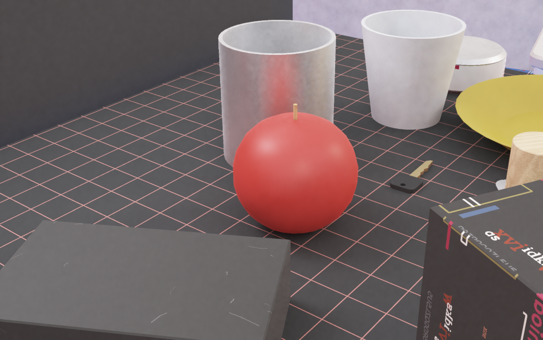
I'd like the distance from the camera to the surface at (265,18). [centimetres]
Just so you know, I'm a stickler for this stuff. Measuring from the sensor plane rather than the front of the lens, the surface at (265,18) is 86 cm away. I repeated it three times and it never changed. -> 86 cm
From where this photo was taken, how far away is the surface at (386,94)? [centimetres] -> 59.4 cm
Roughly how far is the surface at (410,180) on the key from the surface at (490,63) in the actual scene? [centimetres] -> 20.6 cm
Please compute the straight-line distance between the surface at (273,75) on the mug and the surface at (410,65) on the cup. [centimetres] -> 13.5 cm
